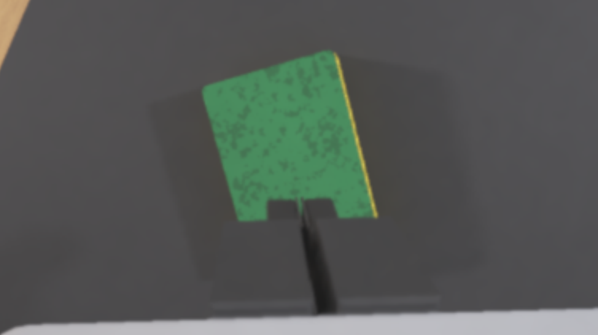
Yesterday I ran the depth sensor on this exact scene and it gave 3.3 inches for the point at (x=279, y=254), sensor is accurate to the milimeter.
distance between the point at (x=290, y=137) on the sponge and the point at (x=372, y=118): 1.4 inches
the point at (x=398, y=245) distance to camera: 3.4 inches
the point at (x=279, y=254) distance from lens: 3.3 inches
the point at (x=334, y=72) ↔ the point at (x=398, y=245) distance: 3.7 inches
